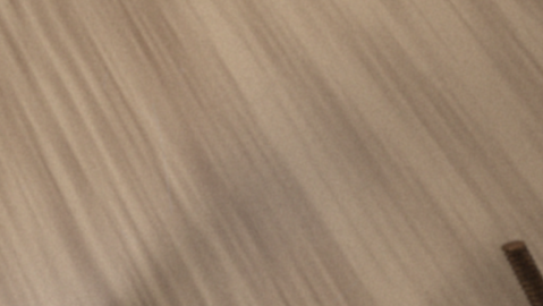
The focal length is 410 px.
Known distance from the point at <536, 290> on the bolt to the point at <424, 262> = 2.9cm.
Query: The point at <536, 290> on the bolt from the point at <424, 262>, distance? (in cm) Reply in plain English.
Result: It comes to 2.9cm.
